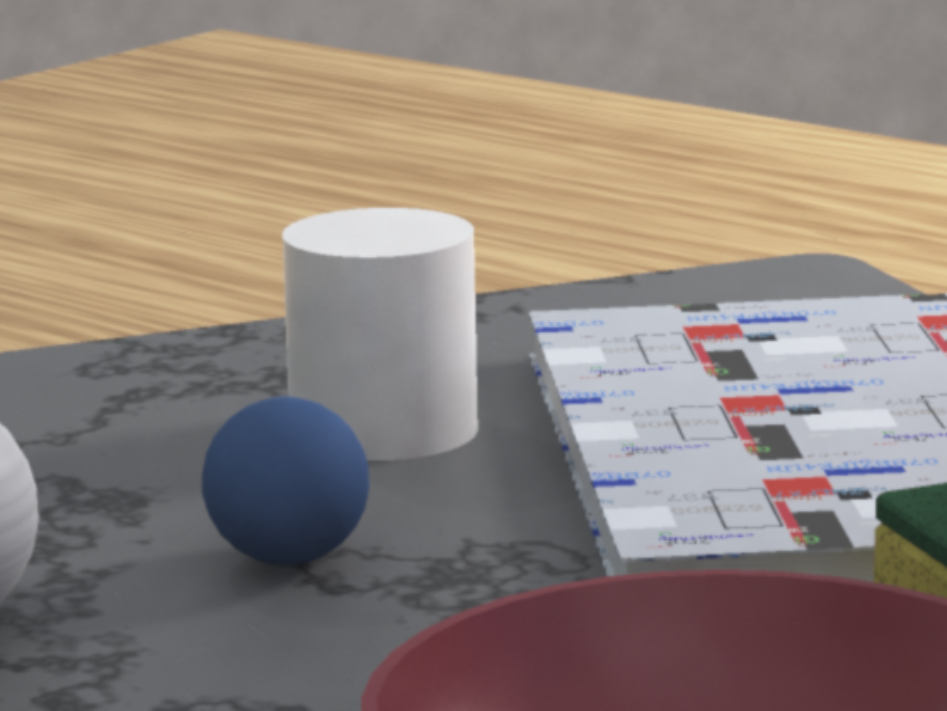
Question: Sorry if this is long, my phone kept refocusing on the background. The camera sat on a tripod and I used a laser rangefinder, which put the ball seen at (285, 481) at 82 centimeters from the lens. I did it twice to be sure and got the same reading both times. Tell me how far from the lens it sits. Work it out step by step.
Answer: Distance: about 82.0 cm (your figure)
There's nothing to calculate: the depth is 82.0 cm.
